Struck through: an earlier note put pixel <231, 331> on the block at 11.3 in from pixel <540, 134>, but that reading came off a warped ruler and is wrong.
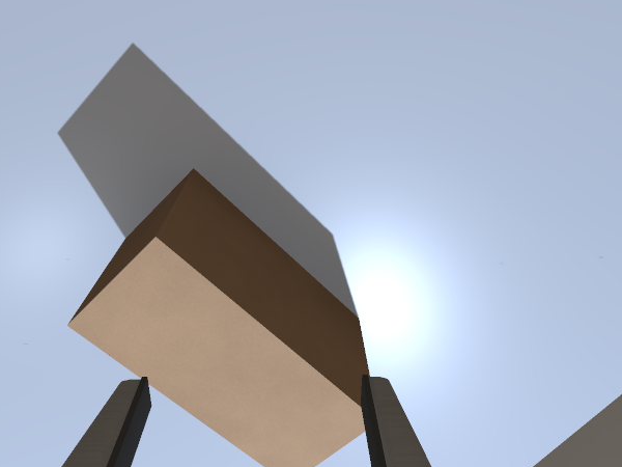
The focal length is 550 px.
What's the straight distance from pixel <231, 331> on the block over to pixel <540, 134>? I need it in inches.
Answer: Approx. 6.9 in.
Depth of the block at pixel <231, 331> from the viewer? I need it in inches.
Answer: Approx. 8.4 in.
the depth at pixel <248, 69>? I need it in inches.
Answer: Approx. 9.9 in.
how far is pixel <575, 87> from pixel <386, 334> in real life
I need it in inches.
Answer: Approx. 6.2 in.
